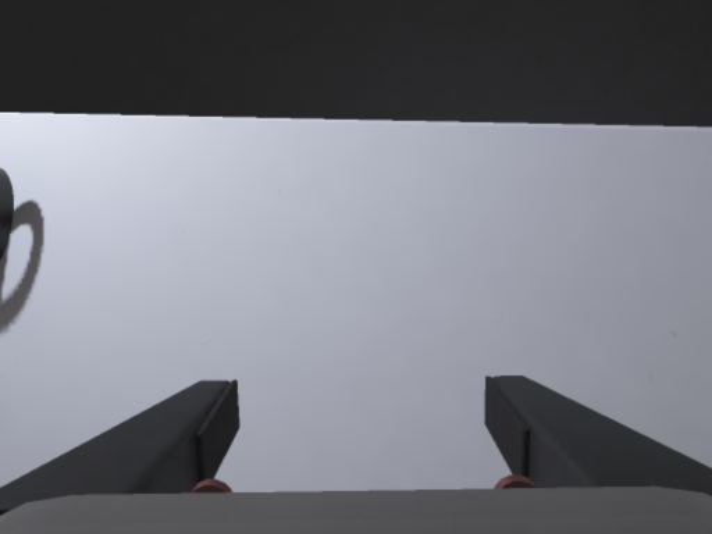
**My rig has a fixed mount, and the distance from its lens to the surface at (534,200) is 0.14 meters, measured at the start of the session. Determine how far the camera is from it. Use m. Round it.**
Relative to the camera, the surface at (534,200) sits at a depth of 0.14 meters.

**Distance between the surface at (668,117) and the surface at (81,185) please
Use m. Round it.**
The surface at (668,117) and the surface at (81,185) are 0.78 meters apart.

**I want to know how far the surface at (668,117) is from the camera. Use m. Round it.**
Seen from the camera, the surface at (668,117) lies at a depth of 0.71 meters.

